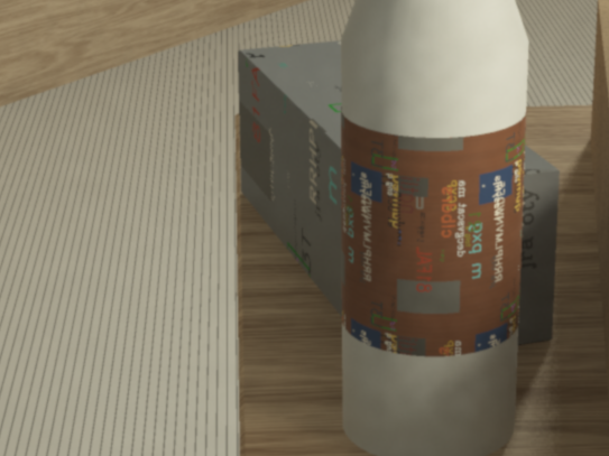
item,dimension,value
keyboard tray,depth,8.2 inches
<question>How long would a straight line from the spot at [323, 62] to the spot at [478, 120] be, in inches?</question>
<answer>approx 9.7 inches</answer>
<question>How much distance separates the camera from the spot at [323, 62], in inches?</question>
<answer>Somewhere near 30.5 inches.</answer>
